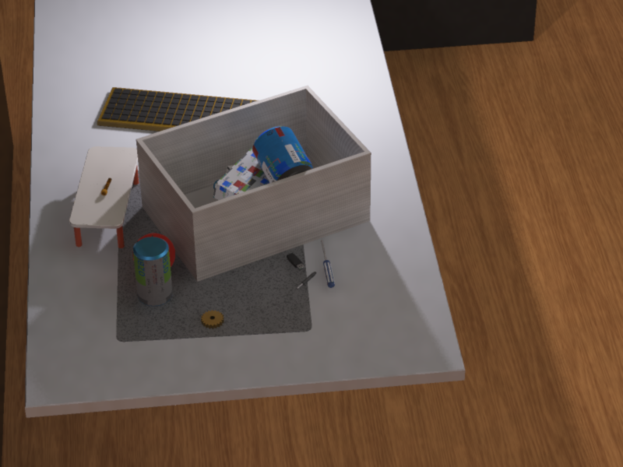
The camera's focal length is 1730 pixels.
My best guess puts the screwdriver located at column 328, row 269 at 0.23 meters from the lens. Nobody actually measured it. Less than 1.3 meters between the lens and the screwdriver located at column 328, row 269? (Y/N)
N
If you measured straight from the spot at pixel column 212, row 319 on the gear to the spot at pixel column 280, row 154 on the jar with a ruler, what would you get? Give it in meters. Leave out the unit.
0.34
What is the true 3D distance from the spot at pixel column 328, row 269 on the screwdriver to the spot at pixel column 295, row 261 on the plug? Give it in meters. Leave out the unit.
0.07
